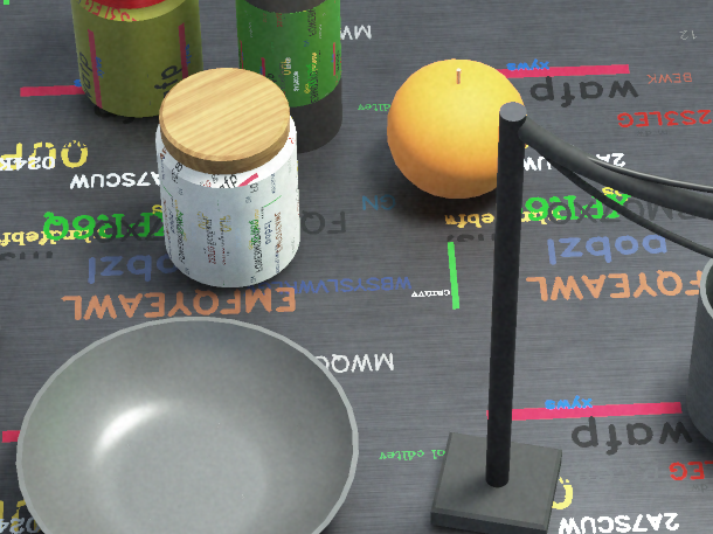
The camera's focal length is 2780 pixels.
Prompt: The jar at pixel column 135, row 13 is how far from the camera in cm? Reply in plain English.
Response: 160 centimetres or so.

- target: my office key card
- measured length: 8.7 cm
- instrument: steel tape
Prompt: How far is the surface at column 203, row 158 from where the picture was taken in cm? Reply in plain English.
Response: It's roughly 150 centimetres from the lens.

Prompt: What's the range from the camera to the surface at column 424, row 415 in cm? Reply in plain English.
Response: Somewhere near 152 centimetres.

